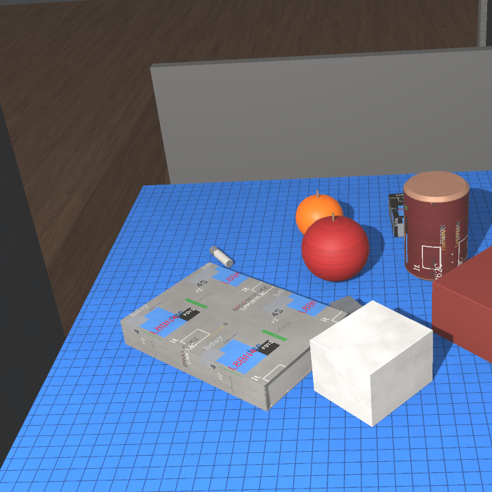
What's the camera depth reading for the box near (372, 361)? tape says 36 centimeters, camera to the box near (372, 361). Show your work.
Depth = 36.0 cm, as given
So the depth is 36.0 cm.
